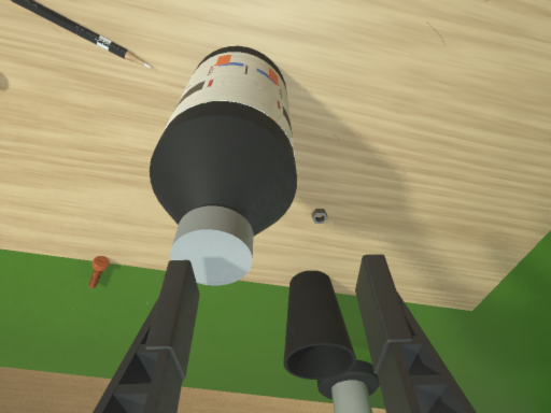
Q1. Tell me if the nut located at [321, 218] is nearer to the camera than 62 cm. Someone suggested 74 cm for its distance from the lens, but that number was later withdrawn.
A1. yes

